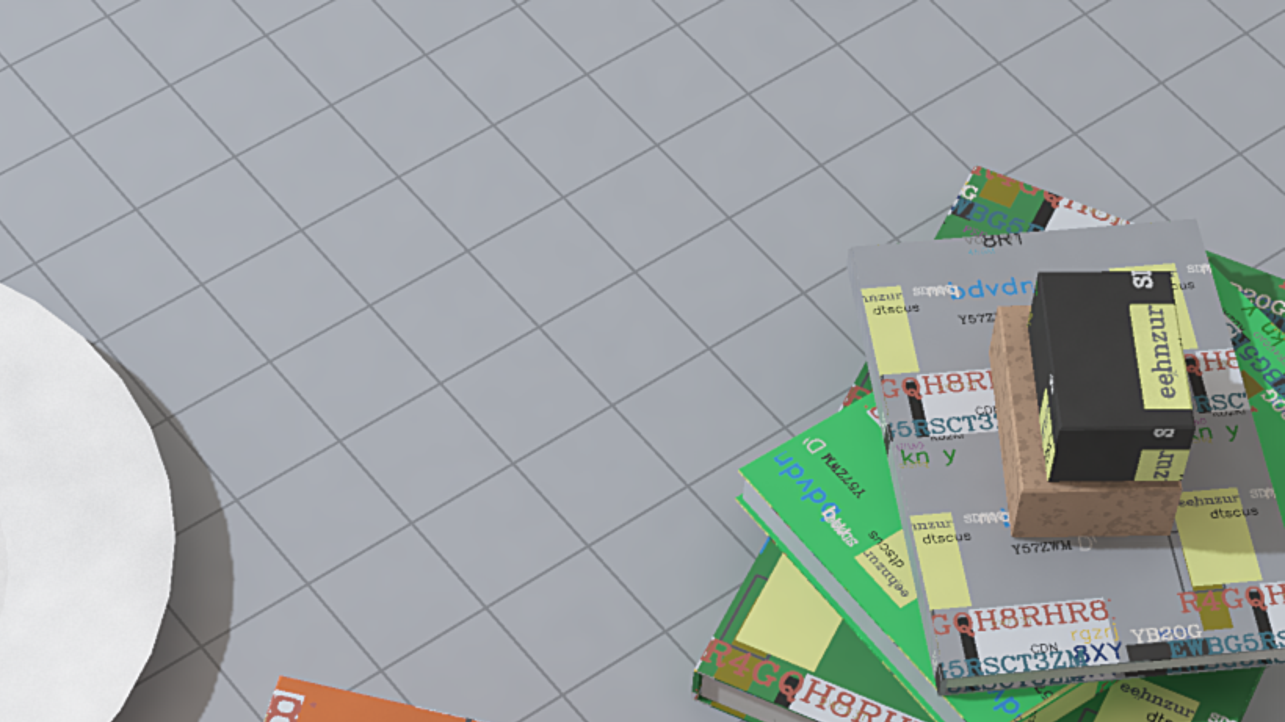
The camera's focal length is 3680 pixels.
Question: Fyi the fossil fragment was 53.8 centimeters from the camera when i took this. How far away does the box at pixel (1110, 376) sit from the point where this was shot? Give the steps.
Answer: Real span ~ 6.7 cm
Edges: (1097, 271), (1124, 480)
Span in the image = sqrt((1124 - 1097)**2 + (480 - 271)**2) = 211 px
Distance from the camera = focal length * real span / span in the image = 3680 * 6.7 / 211 = 116.9 cm
